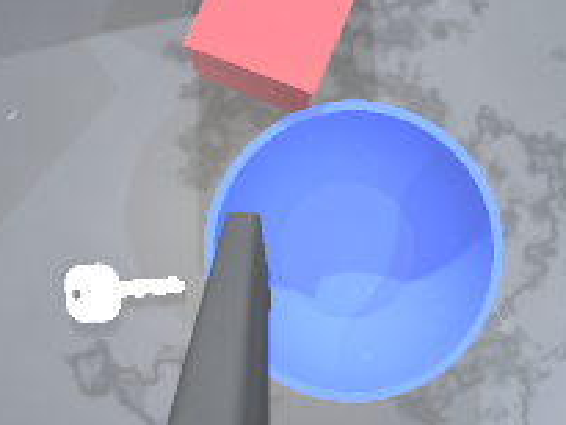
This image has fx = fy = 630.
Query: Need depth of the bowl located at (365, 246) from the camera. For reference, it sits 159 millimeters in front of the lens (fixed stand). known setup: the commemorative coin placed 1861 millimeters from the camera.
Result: 159 millimeters.
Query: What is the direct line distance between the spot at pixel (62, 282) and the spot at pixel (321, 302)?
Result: 69 millimeters.
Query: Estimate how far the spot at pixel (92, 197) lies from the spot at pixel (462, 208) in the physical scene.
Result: 95 millimeters.
